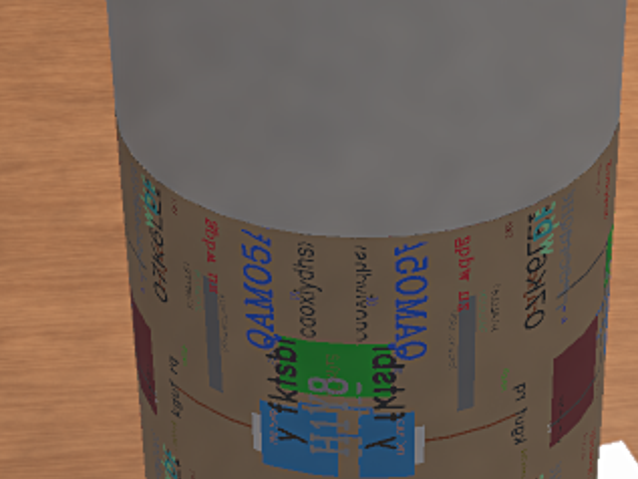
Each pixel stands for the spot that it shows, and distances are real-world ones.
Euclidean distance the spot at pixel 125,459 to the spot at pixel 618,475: 130 cm.
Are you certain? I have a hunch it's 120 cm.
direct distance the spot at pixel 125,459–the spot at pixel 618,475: 130 cm.
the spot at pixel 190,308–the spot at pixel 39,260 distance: 169 cm.
